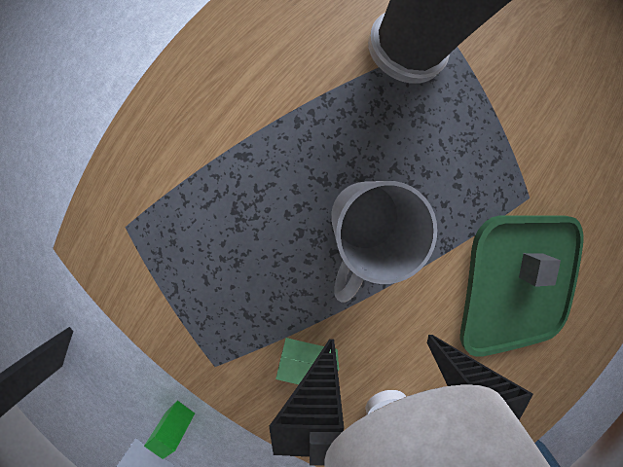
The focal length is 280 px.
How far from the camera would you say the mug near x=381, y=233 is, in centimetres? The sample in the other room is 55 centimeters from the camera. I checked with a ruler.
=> 29cm
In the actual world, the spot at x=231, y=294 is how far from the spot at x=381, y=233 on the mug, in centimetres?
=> 18.2cm
